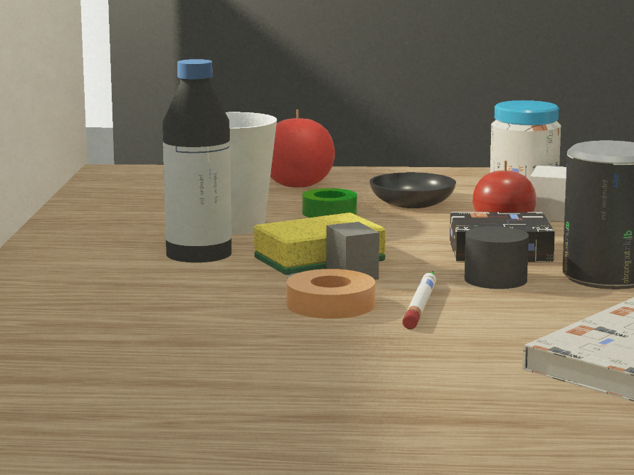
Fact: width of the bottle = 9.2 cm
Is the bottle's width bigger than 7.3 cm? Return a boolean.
True
